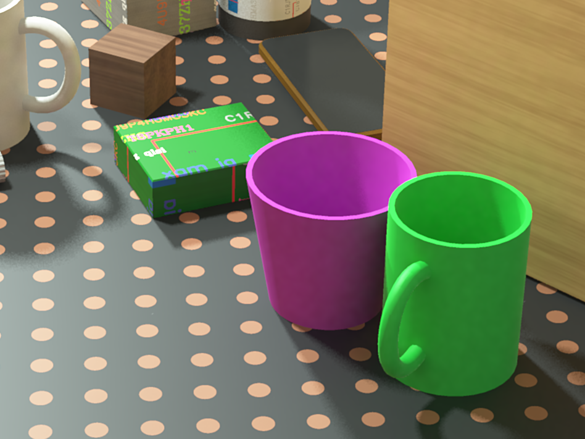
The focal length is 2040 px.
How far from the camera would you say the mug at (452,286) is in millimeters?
1020 mm
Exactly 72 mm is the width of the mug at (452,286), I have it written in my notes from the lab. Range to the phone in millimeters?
1333 mm
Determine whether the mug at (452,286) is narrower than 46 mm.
no
